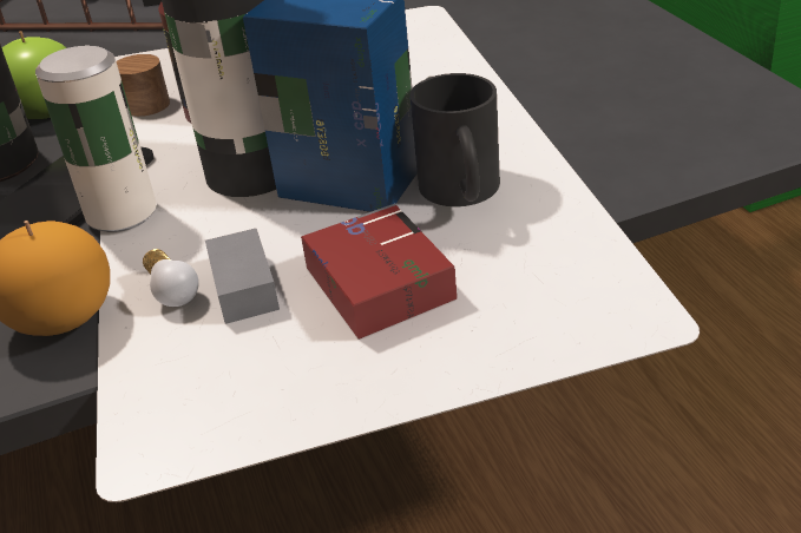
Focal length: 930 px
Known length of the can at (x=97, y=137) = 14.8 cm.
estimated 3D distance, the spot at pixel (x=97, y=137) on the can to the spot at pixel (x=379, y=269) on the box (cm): 24.6
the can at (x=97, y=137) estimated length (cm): 14.8
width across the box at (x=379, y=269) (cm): 8.4
